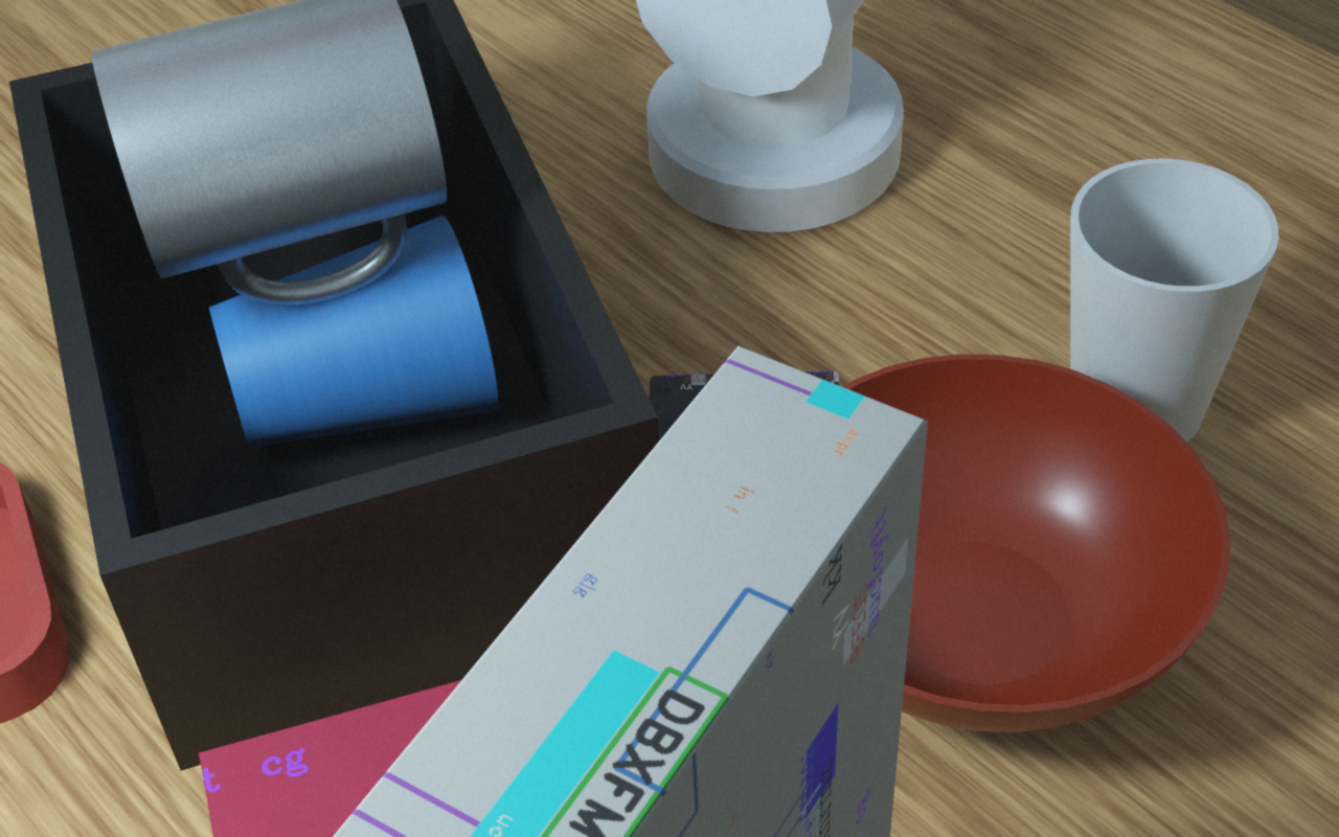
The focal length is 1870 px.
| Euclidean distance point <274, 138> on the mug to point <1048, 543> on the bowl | 349 millimetres |
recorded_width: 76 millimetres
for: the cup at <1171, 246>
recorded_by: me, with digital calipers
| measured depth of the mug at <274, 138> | 688 millimetres |
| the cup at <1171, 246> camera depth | 808 millimetres |
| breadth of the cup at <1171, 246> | 76 millimetres |
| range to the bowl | 776 millimetres |
